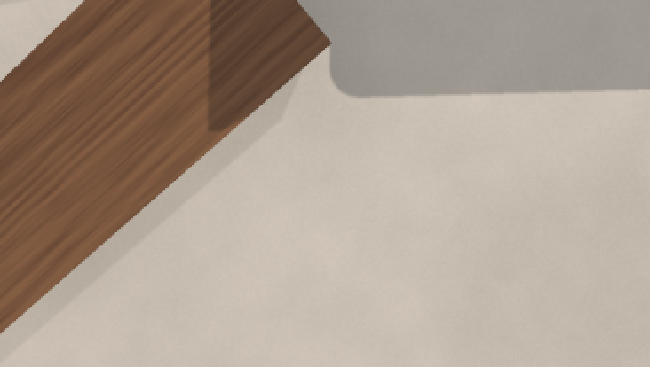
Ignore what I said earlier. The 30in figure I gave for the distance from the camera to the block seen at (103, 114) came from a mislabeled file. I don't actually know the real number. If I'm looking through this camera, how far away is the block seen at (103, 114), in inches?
7.6
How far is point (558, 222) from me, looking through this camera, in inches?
9.7
